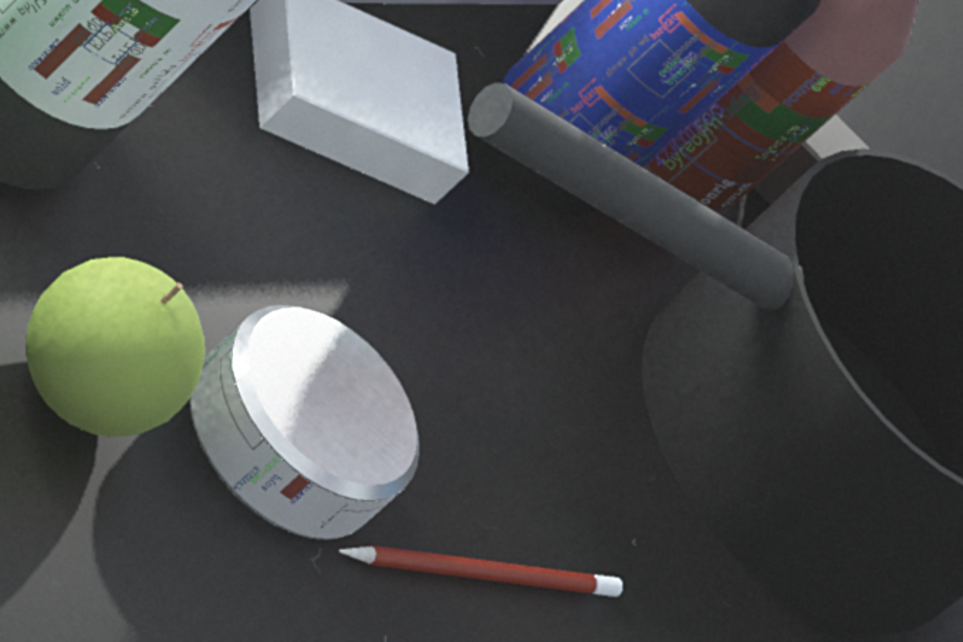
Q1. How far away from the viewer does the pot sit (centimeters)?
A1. 267 cm

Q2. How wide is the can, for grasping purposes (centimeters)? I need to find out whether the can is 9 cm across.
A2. 8 cm

